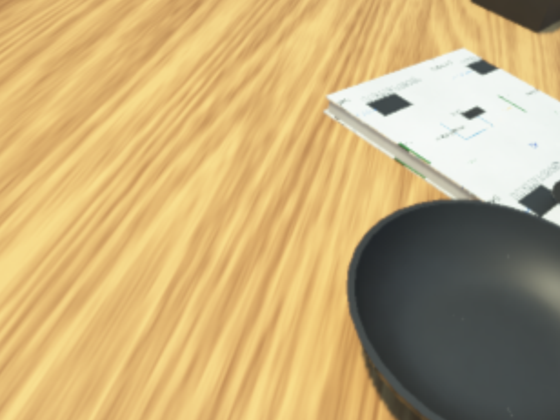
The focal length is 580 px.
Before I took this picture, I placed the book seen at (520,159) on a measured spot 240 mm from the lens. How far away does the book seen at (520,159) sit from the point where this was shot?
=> 240 mm
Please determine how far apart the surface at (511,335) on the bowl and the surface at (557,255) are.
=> 35 mm
